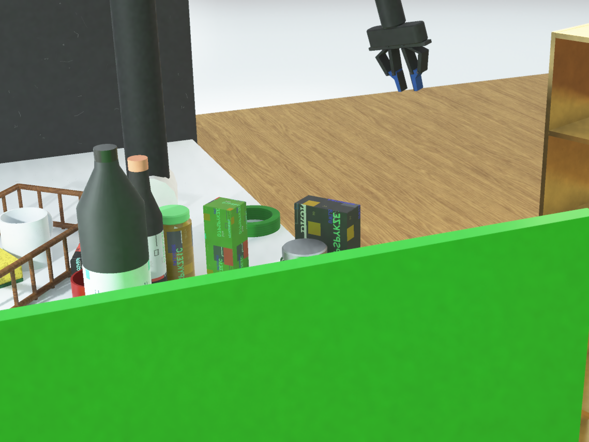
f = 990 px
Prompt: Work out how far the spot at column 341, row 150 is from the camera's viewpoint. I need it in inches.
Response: about 209.8 in

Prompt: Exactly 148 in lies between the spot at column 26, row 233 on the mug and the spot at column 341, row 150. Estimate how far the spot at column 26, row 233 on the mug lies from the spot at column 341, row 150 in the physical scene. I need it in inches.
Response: 148 in

